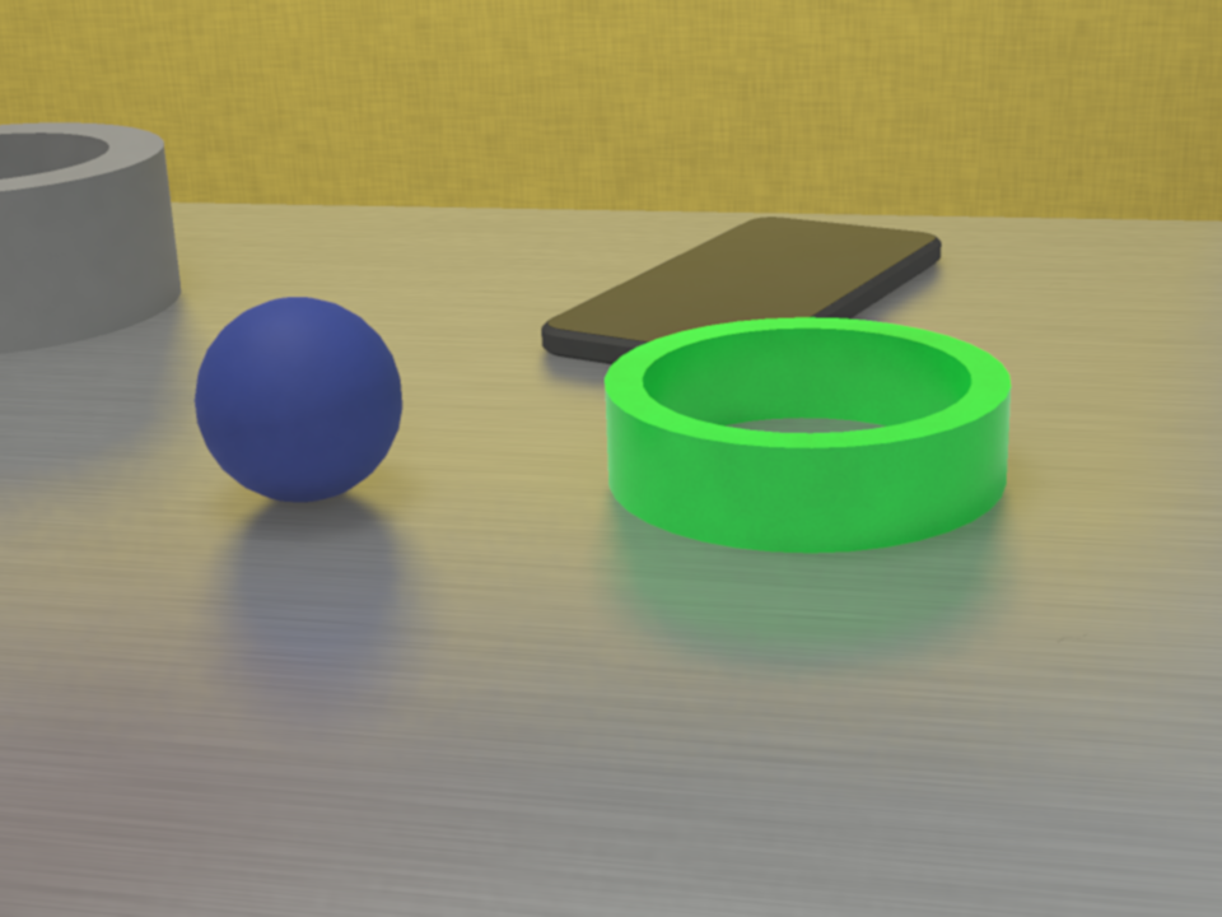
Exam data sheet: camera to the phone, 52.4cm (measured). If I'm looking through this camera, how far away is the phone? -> 52.4cm.
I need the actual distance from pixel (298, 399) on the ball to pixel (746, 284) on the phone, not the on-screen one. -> 18.2cm.
